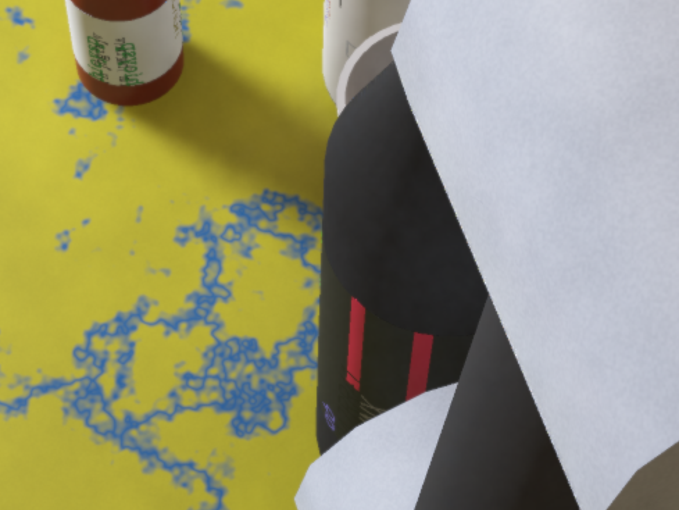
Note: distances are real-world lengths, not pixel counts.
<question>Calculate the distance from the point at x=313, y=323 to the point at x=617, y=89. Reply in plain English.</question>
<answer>It's about 46.8 centimetres.</answer>
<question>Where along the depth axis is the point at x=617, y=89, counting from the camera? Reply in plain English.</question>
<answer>Its depth is about 29.9 centimetres.</answer>
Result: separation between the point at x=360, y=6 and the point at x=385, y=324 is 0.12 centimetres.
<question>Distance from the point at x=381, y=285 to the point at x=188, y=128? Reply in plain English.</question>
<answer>About 24.8 centimetres, straight-line.</answer>
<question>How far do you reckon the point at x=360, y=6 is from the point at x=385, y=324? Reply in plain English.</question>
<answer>That 0.12 centimetres doesn't fit this picture. I'd estimate 18 centimetres.</answer>
